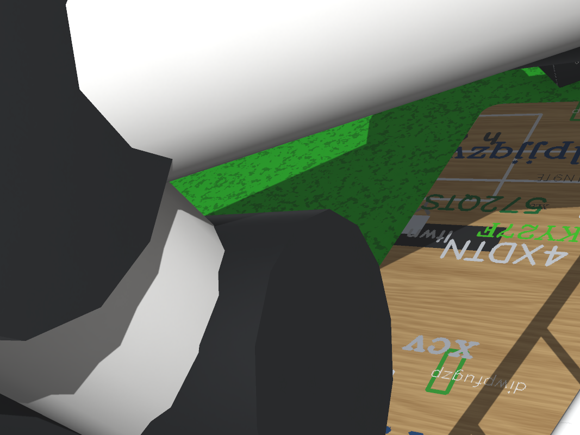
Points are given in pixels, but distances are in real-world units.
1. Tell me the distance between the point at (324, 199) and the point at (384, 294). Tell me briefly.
Somewhere around 363 mm.
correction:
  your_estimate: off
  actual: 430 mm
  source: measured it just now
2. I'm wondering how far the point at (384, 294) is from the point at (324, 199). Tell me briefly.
The stated value is 430 mm.
